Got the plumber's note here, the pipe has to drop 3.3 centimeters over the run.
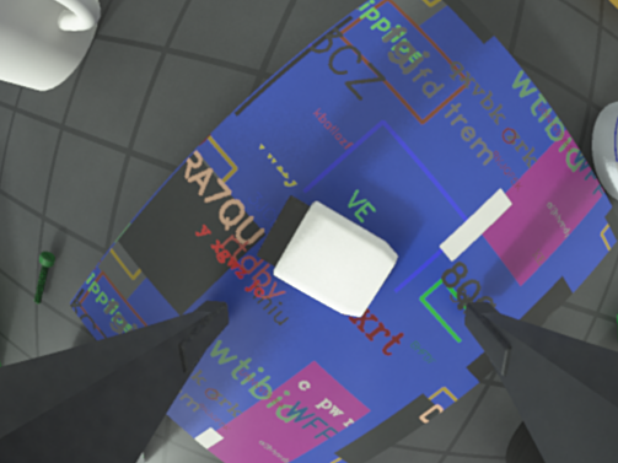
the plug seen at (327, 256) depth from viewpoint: 11.9 centimeters.
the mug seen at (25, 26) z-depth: 9.8 centimeters.
